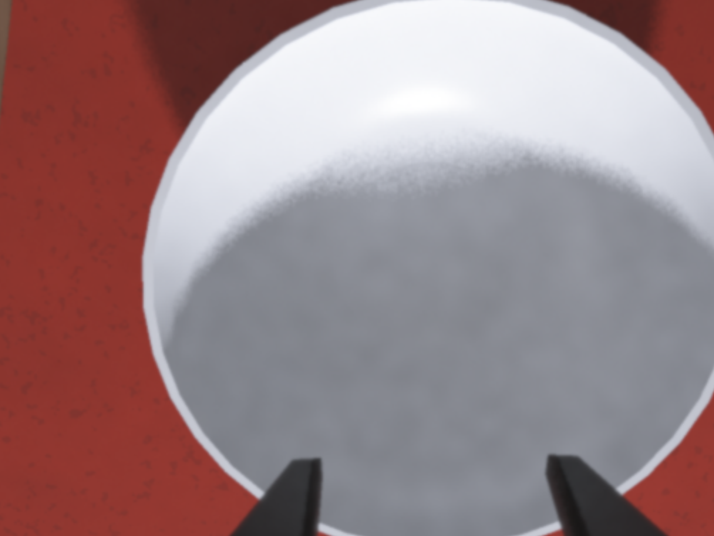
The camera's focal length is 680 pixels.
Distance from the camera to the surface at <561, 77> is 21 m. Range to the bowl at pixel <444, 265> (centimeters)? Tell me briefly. Roughly 25 cm from the viewpoint.
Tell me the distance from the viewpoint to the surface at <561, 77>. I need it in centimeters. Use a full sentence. I think there's been a mix-up: it looks like 20.6 cm, not 21 m.
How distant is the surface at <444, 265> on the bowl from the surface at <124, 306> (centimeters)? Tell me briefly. That's roughly 12.4 cm.
